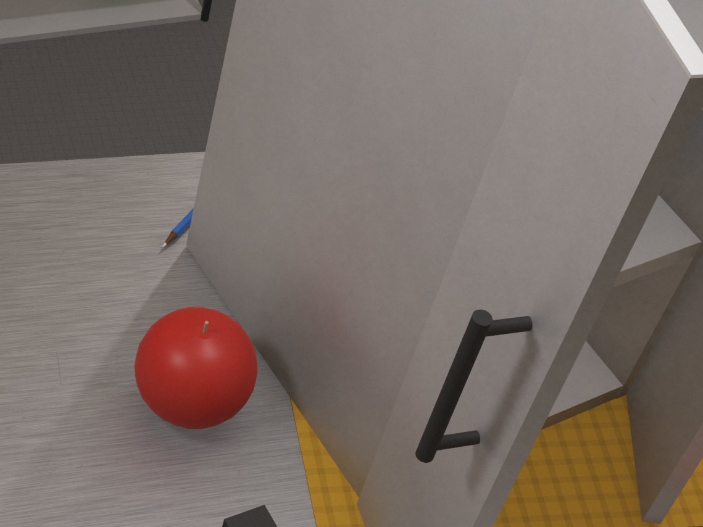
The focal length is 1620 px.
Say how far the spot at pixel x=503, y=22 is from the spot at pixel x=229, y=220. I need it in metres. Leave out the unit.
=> 0.381
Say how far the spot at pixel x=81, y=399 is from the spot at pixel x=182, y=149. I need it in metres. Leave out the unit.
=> 1.388
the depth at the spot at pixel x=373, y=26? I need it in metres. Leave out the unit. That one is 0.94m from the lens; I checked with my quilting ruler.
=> 0.94
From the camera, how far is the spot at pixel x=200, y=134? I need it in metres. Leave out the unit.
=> 2.518
